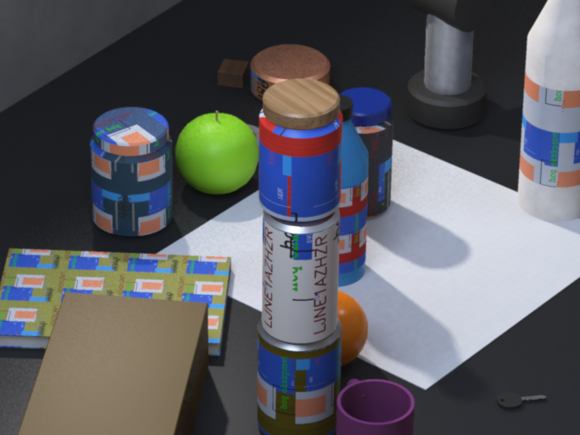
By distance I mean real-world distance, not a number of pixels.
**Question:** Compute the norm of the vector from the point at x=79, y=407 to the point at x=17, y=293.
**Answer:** 0.9ft

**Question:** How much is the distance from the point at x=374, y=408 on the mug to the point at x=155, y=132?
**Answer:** 1.5ft

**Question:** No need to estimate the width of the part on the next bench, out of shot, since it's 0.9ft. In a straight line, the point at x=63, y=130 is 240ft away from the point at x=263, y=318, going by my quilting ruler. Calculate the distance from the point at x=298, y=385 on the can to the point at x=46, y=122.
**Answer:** 2.1ft

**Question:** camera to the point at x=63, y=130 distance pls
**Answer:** 10.2ft

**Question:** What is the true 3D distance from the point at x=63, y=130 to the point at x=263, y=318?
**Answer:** 240ft can't be right. It looks like about 1.9ft.

